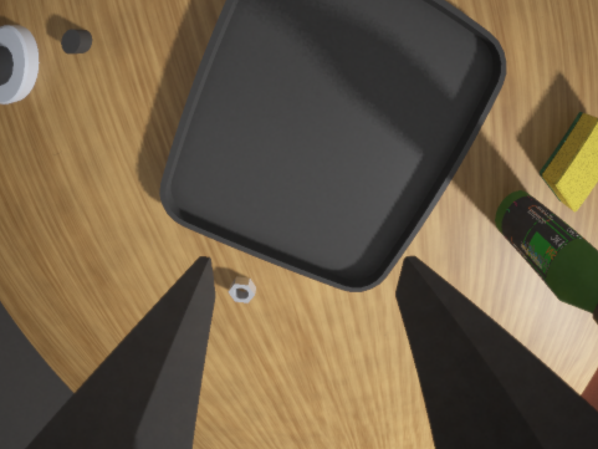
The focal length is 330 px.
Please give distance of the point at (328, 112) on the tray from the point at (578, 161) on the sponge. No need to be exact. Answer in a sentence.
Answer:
The distance is about 0.27 m.
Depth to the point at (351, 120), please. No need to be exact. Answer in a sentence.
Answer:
Its depth is about 0.28 m.
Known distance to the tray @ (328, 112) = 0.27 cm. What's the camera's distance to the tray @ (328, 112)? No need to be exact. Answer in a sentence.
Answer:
0.27 cm can't be right. It looks like about 0.27 m.
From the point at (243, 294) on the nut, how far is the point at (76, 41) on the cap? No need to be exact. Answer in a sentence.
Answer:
It comes to 0.32 m.
